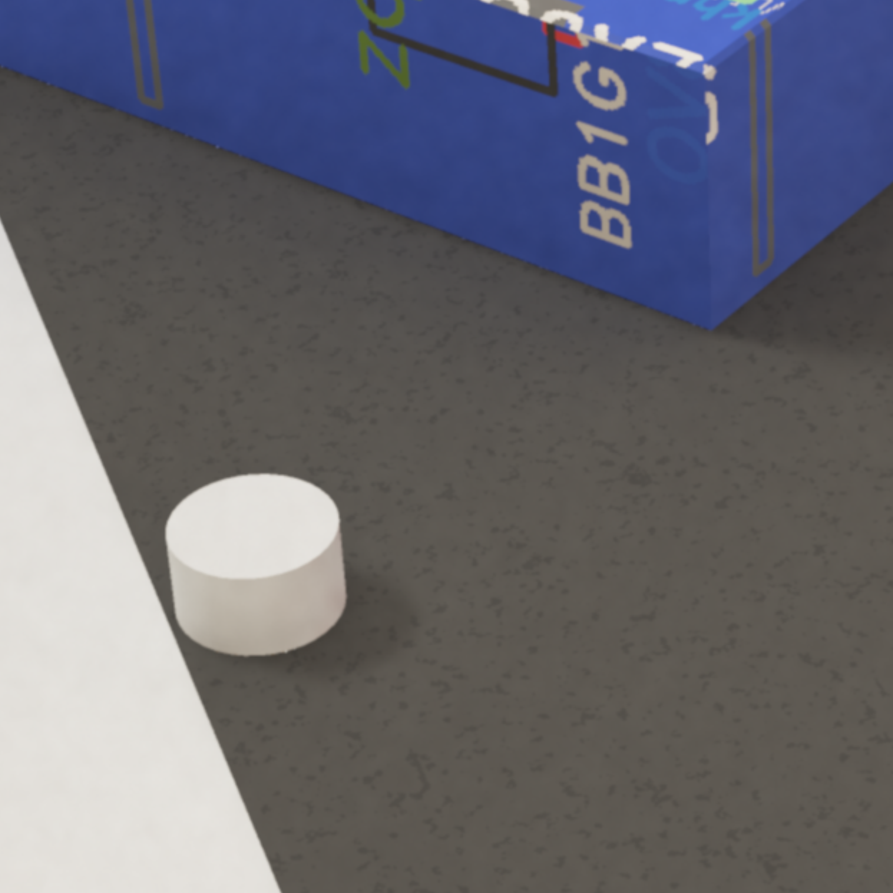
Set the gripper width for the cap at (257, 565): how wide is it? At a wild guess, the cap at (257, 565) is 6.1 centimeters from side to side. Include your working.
Distance from the camera ≈ 44.1 cm
Edges: (171, 573), (341, 557)
Size in the image = √((341 - 171)² + (573 - 557)²) = 171 px
Focal length ≈ 3840 px
Real size = distance from the camera × size in the image / focal length = 44.1 × 171 / 3840 = 2.0 cm
